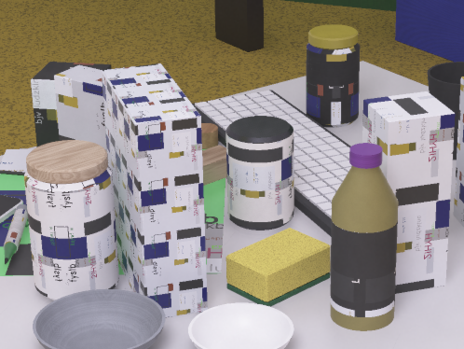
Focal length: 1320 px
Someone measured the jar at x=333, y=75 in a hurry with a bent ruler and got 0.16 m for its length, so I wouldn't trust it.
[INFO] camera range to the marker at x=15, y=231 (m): 1.44
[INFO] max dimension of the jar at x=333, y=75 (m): 0.13
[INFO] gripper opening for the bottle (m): 0.06
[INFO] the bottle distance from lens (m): 1.21
